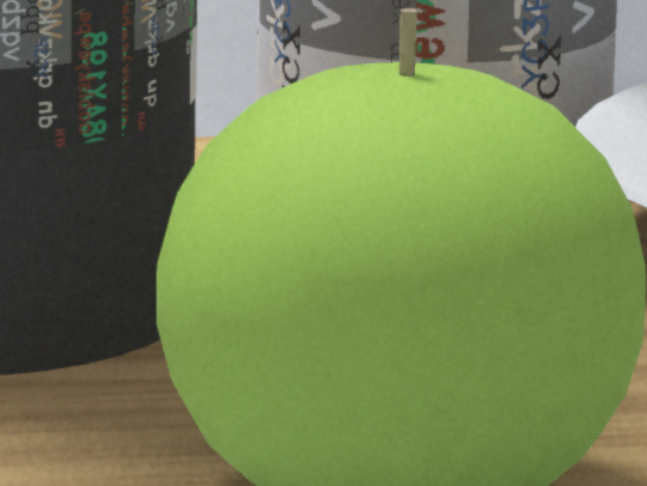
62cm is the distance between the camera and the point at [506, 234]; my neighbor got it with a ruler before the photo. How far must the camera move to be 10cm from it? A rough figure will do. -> 52cm
